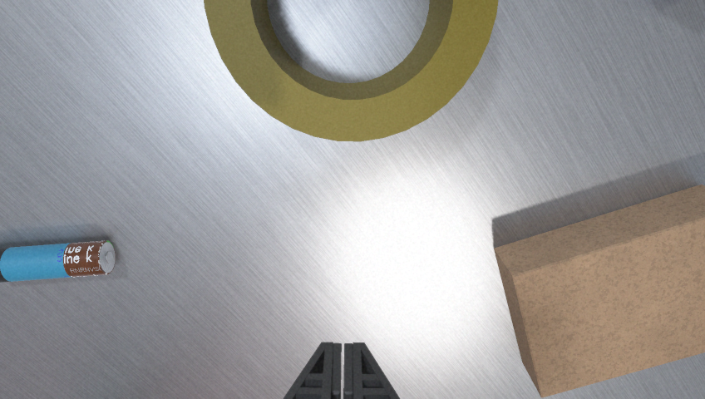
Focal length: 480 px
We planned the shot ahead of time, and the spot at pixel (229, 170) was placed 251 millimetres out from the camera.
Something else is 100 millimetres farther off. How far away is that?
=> 351 millimetres.
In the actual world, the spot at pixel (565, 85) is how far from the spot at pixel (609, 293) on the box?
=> Roughly 110 millimetres.
